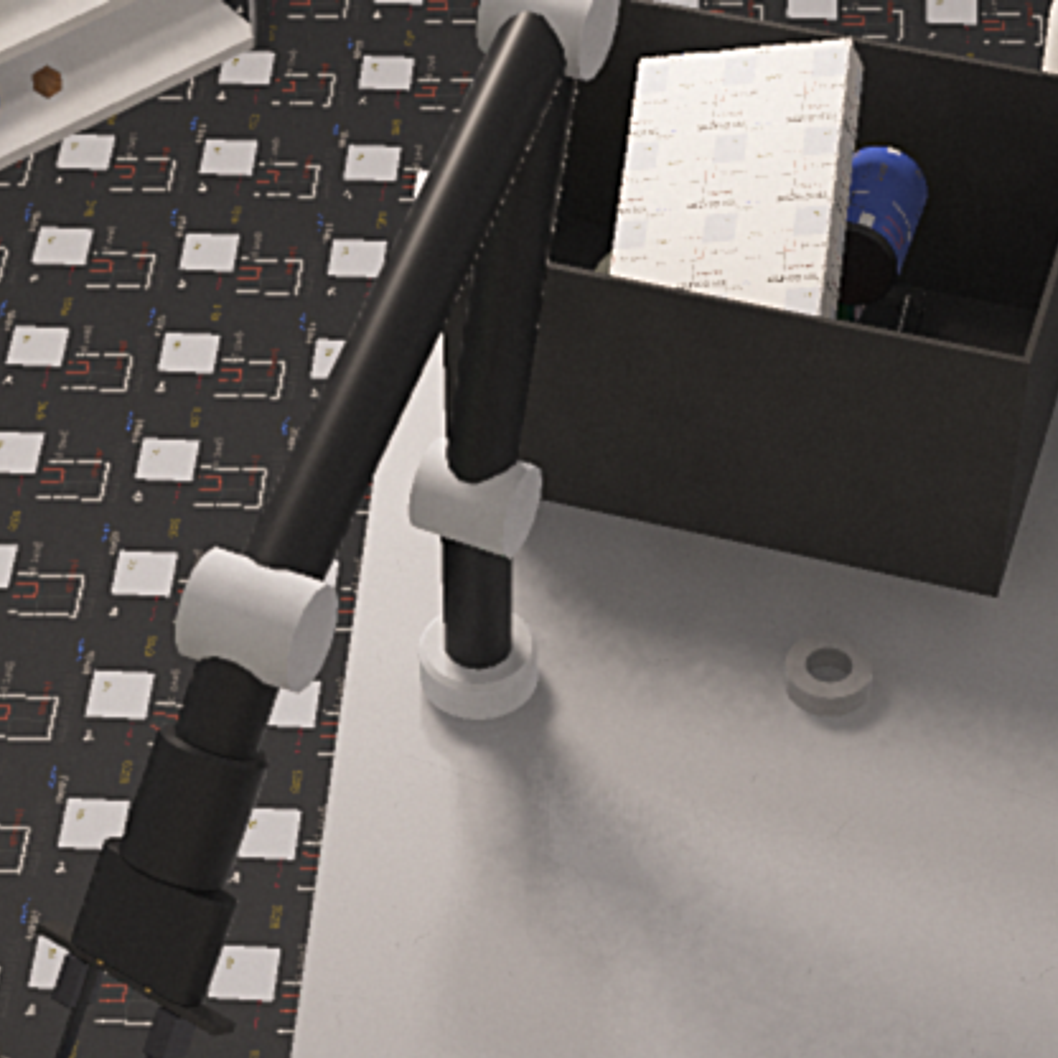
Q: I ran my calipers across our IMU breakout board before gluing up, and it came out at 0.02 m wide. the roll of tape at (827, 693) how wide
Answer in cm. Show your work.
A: Distance from the camera ≈ 232.1 cm
Opposite edges: (784, 675), (871, 675)
Apparent size = 871 - 784 = 87 px
Focal length ≈ 3470 px
Physical size = distance from the camera * apparent size / focal length = 232.1 * 87 / 3470 = 5.8 cm
